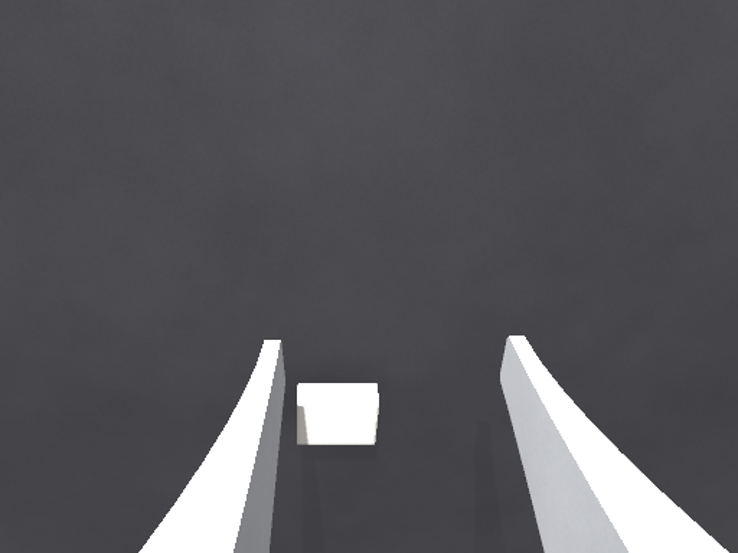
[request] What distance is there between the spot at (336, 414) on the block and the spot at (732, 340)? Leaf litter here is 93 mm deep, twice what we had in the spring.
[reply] 153 mm
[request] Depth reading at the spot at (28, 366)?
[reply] 191 mm
